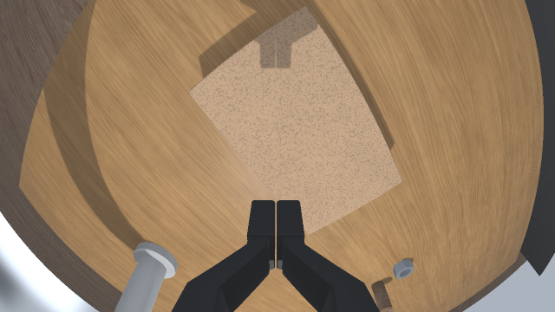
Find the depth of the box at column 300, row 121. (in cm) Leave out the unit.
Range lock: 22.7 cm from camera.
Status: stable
22.7
